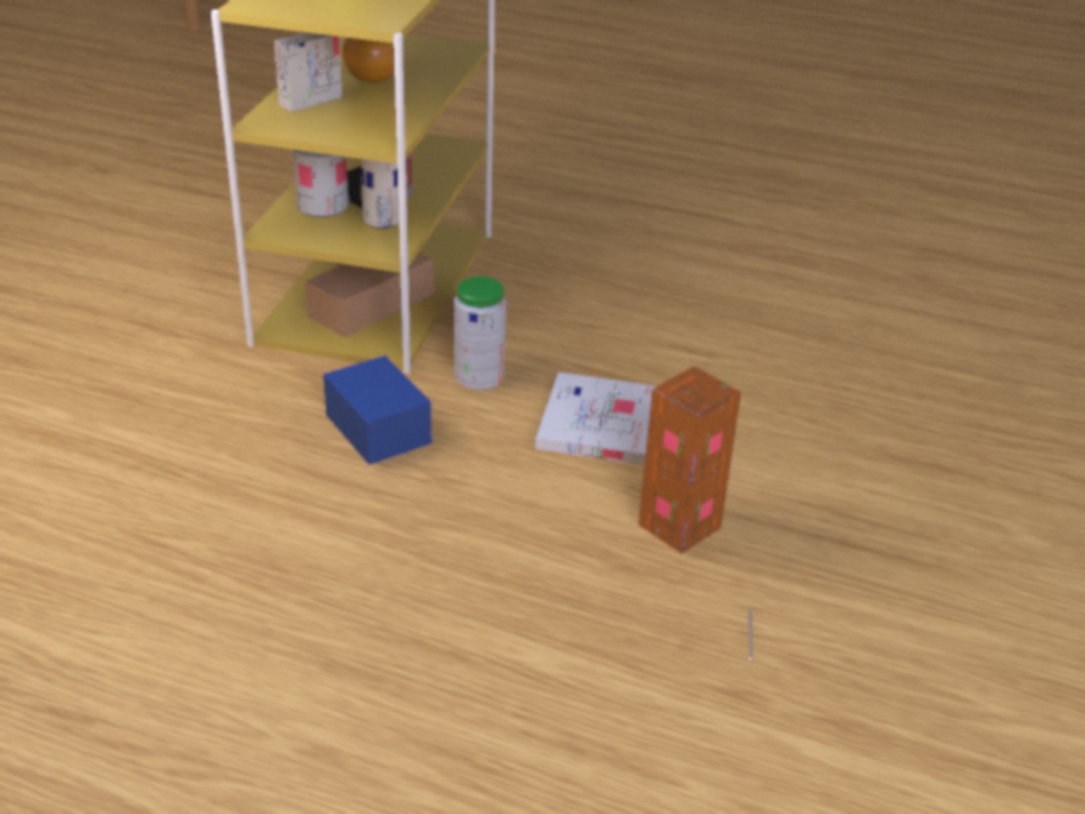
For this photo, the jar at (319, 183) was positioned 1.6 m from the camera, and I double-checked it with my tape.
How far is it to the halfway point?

0.8 m

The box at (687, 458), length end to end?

0.19 m

